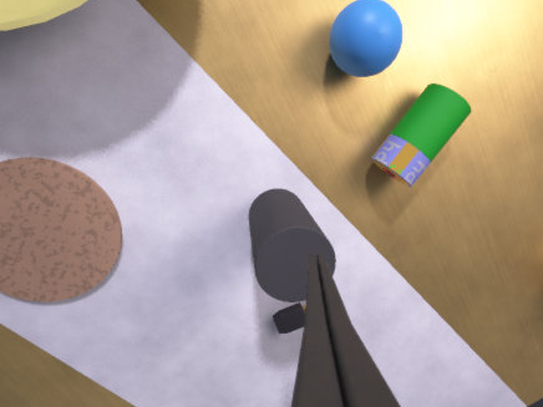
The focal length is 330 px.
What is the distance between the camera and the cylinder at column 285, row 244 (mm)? 161
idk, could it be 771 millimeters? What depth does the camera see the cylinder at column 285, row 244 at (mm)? 161
